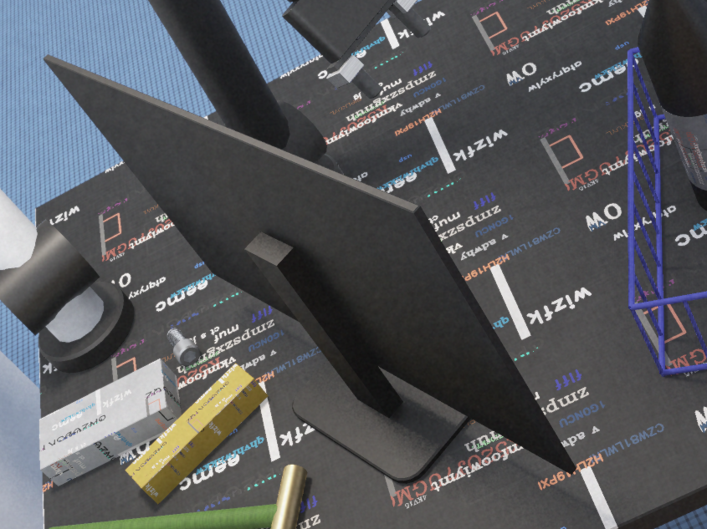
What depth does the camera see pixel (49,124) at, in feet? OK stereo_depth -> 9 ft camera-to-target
9 ft.
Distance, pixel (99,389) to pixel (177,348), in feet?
About 0.3 ft.
